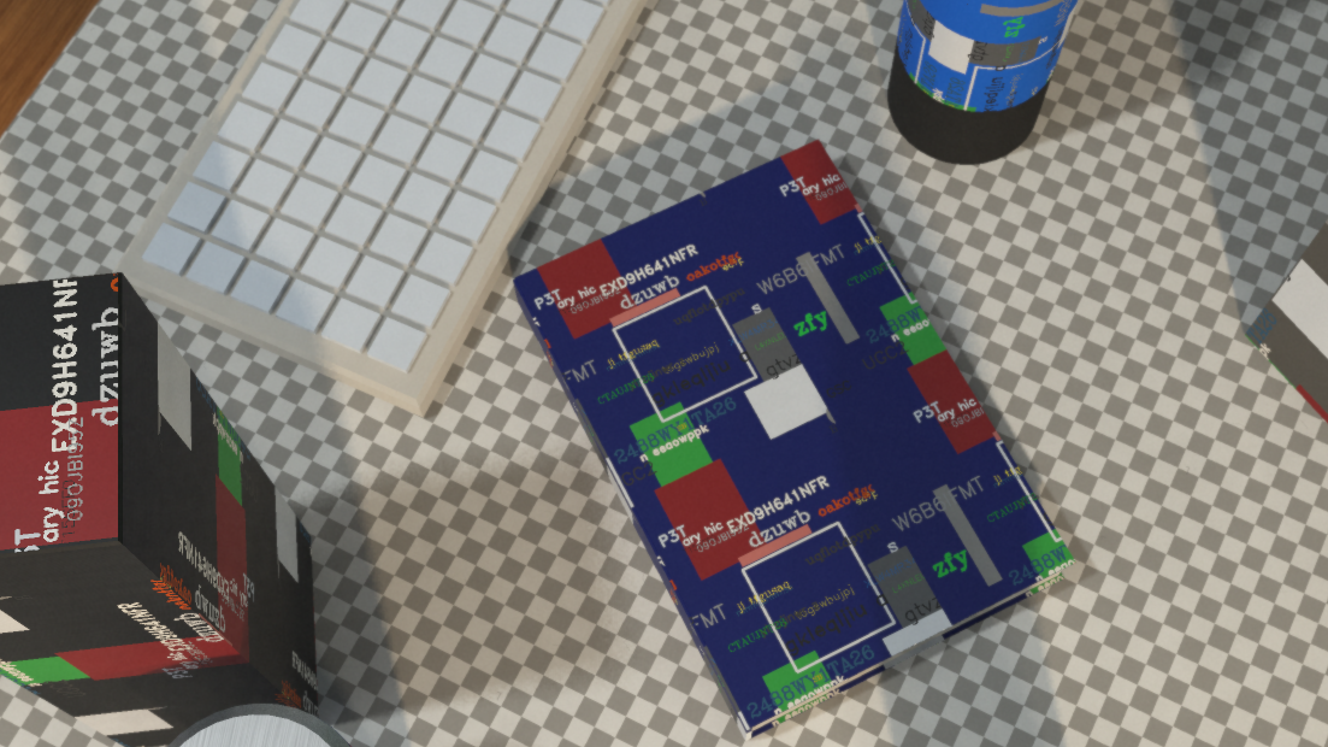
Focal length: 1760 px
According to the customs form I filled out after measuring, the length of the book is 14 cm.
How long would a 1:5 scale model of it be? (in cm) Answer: 2.8 cm
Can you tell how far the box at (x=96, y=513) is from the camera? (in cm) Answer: 30.1 cm
